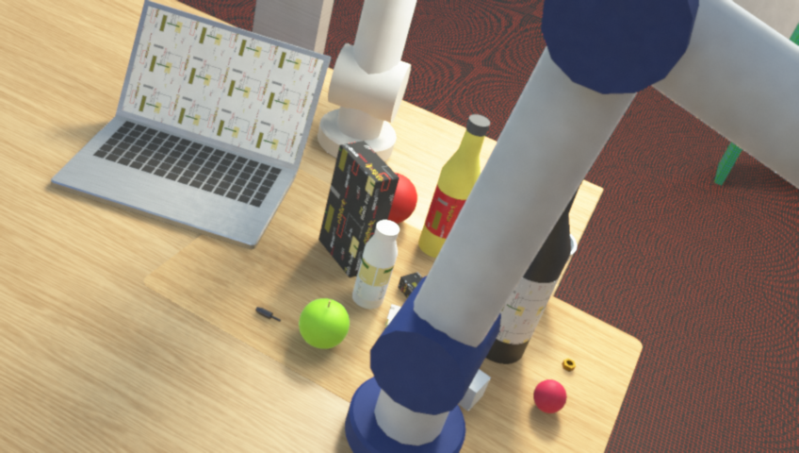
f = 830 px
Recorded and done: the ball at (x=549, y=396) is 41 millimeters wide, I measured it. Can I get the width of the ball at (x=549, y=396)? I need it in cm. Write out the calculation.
Physical size ≈ 4.1 cm (from the question)
So the width is 4.1 cm.
